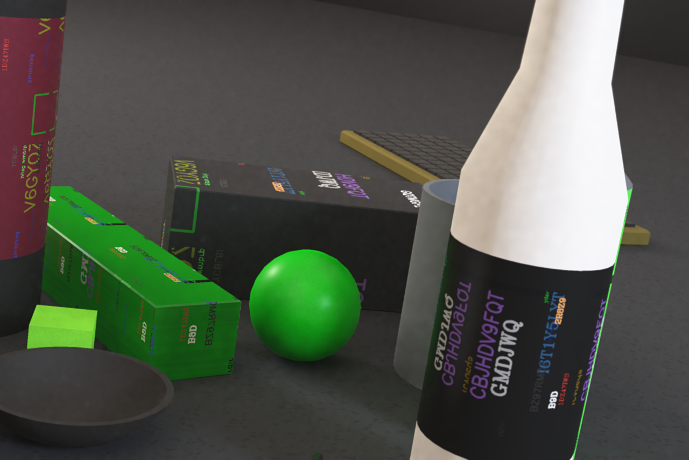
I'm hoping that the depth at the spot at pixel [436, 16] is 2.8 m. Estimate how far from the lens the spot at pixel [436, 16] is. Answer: 3.409 m
